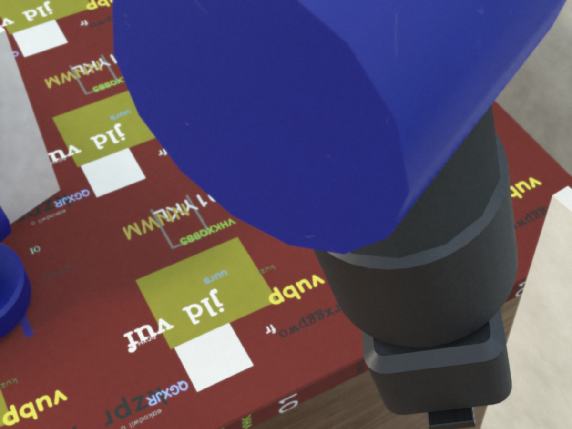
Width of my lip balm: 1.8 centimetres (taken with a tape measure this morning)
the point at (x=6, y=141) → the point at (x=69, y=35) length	31.3 centimetres
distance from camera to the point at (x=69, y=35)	114 centimetres
